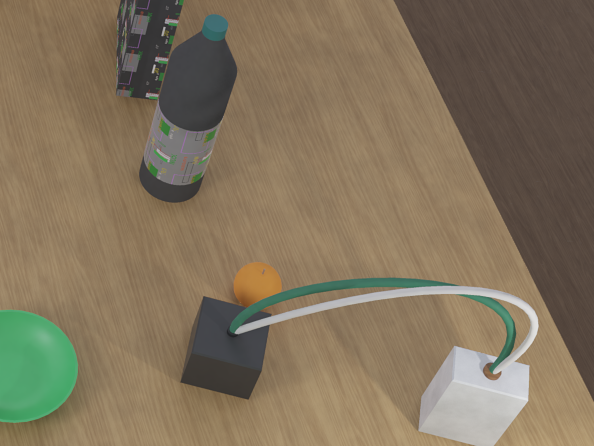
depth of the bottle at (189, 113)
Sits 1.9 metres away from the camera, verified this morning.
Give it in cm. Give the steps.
Depth = 190.0 cm (given)
There's nothing to calculate: the depth is 190.0 cm.
